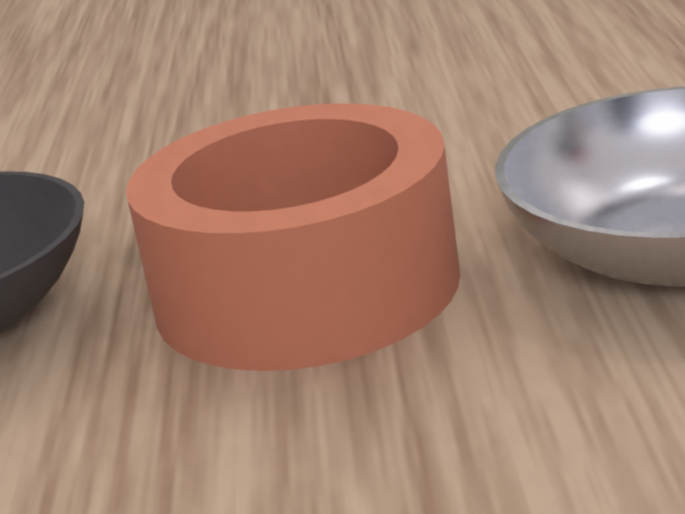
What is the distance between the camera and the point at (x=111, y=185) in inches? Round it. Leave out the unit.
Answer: 24
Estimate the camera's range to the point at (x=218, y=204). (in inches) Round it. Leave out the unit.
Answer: 20
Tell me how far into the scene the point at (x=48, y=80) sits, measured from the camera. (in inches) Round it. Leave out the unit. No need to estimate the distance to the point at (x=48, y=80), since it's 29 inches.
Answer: 29
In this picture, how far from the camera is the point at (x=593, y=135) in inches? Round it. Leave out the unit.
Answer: 20
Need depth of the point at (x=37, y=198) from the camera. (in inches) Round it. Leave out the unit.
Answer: 20
